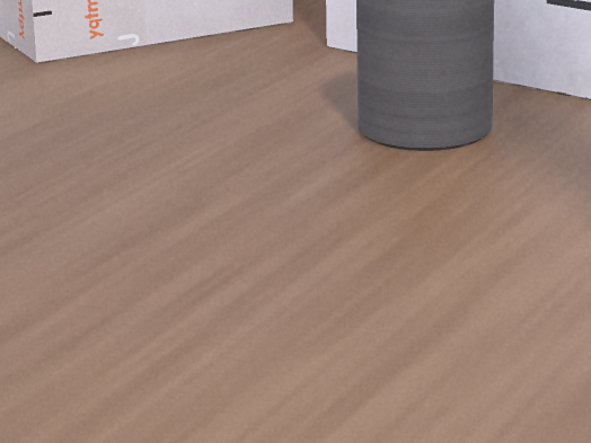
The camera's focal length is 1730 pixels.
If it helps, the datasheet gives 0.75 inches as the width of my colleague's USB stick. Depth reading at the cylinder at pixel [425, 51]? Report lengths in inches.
16.7 inches
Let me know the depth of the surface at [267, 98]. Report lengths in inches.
18.8 inches
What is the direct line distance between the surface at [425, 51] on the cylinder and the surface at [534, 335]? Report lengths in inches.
4.3 inches
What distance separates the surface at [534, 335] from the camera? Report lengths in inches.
13.3 inches
